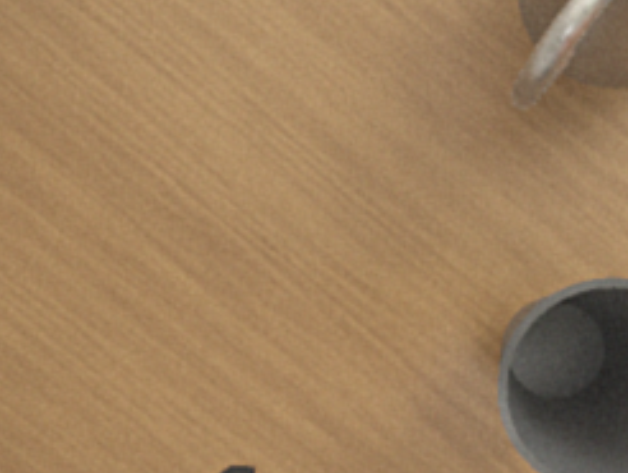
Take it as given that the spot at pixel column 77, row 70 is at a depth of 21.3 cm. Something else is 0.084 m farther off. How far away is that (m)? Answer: 0.297 m
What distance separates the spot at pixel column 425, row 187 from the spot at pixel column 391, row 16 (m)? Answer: approx. 0.057 m
